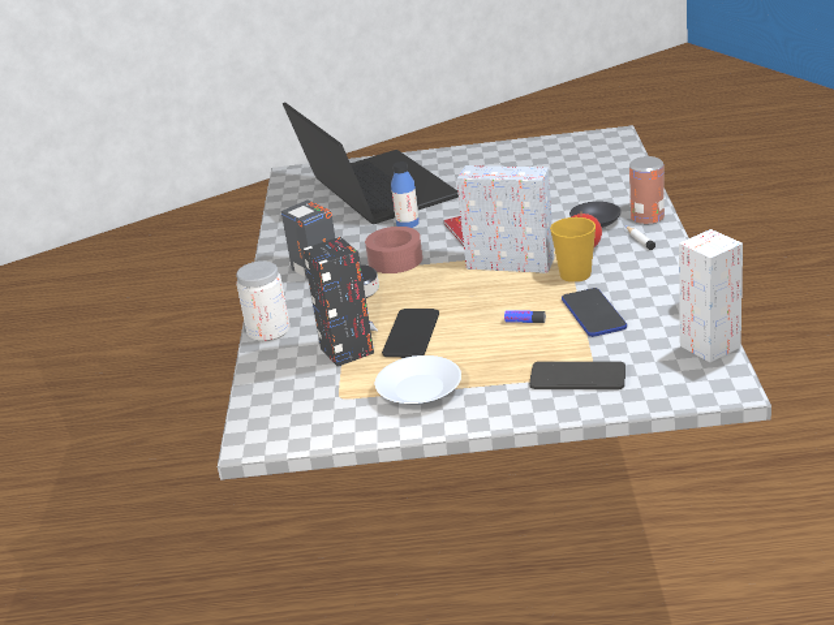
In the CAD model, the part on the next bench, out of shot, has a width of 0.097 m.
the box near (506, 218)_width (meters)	0.17
